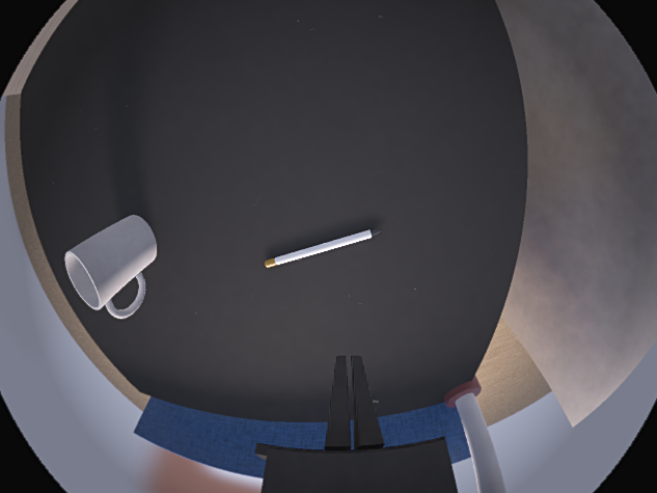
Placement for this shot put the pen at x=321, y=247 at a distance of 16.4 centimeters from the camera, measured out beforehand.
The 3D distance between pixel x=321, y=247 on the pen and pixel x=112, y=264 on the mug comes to 16.8 centimeters.
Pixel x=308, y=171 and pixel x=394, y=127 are 6.7 centimeters apart.
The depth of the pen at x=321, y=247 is 16.4 centimeters.
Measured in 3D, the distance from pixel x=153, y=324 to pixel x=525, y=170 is 44.8 centimeters.
